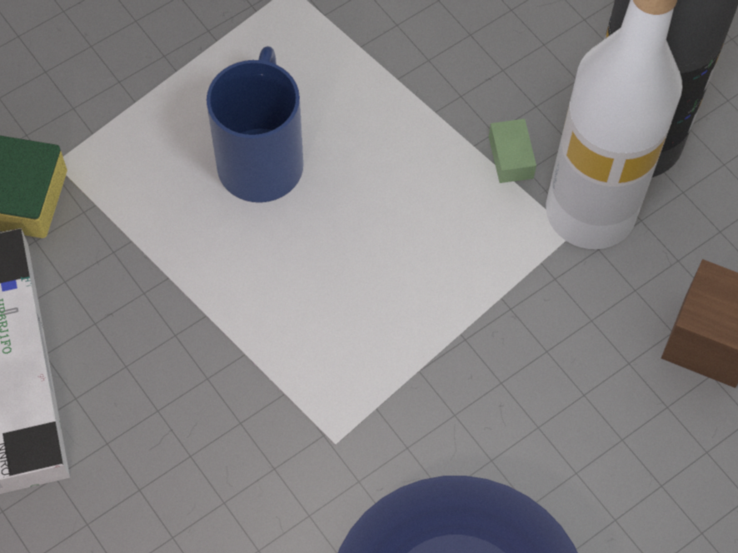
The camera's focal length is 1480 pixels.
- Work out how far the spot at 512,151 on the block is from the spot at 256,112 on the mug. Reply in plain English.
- Measured in 3D, the distance from the spot at 512,151 on the block to the spot at 256,112 on the mug is 22 cm.
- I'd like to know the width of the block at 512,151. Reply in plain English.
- The span of the block at 512,151 from edge to edge is 3 cm.
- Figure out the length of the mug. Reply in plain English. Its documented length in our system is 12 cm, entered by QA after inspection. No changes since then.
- The span of the mug along its longest direction is 12 cm.
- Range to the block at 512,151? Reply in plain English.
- The camera sees the block at 512,151 at a depth of 124 cm.
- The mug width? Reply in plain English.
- The true width of the mug is 7 cm.
